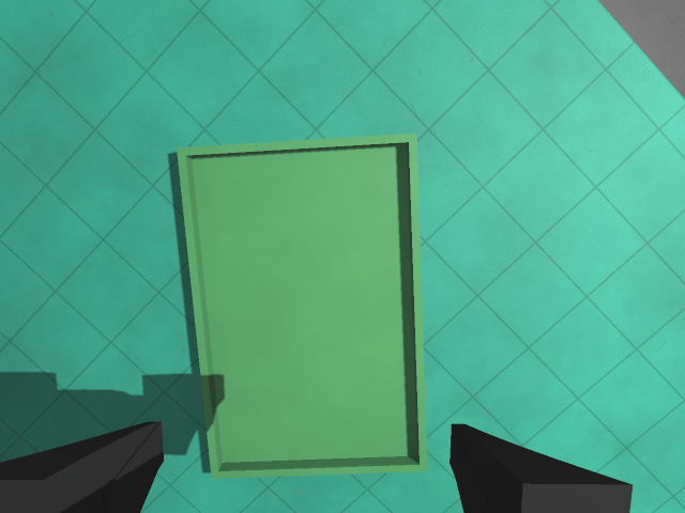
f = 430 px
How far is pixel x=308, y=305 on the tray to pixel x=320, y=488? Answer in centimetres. 11.5
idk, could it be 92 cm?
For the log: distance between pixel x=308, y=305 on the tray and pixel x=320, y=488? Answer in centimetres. 11.5
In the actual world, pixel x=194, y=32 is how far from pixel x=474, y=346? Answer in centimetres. 22.9
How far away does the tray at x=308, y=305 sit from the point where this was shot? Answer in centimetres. 24.3
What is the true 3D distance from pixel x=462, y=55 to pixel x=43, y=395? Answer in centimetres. 30.8
